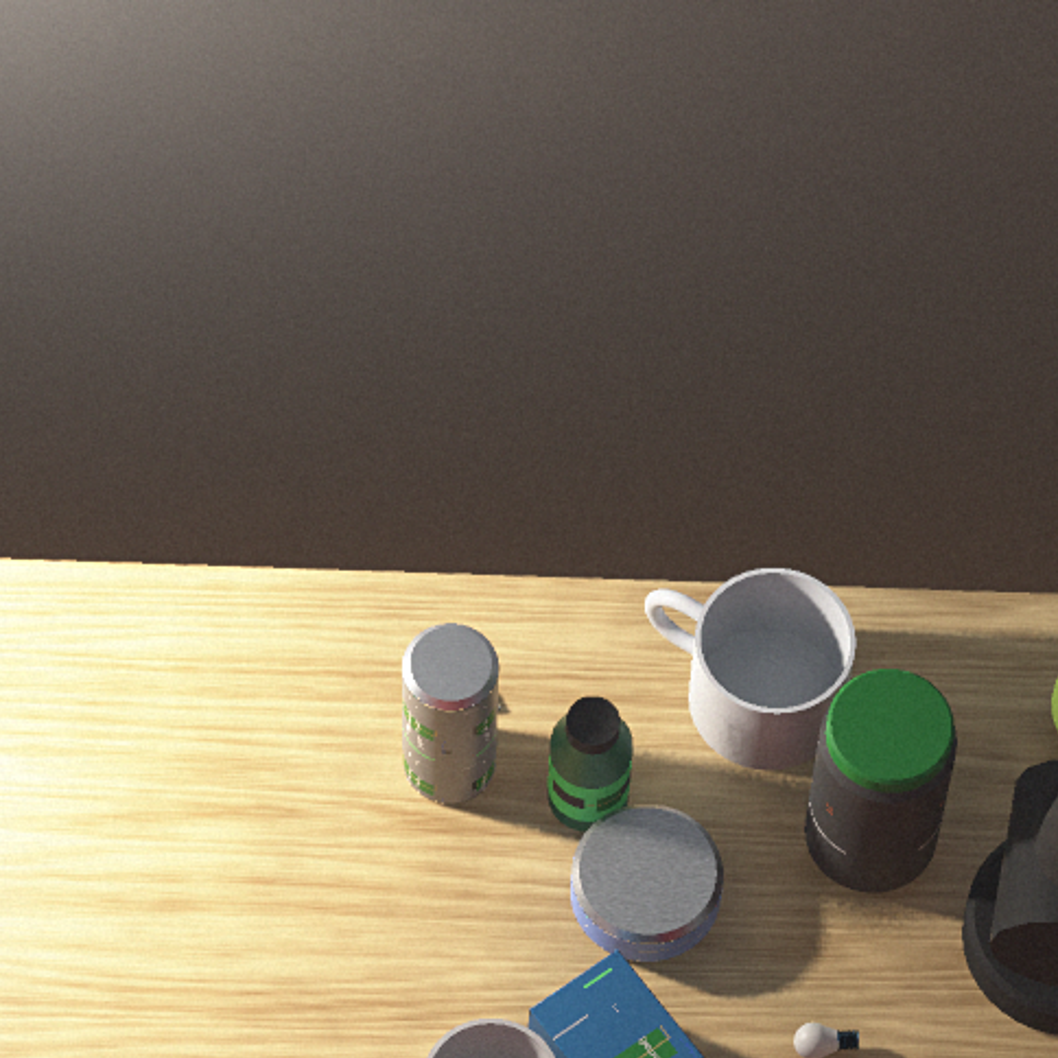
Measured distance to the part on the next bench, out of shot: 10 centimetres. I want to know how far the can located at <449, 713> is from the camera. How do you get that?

Actual size ≈ 5.2 cm
Endpoints: (403, 713), (497, 713)
Apparent size = 497 − 403 = 94 px
Focal length ≈ 5560 px
Depth = focal length × actual size / apparent size = 5560 × 5.2 / 94 = 307.6 cm
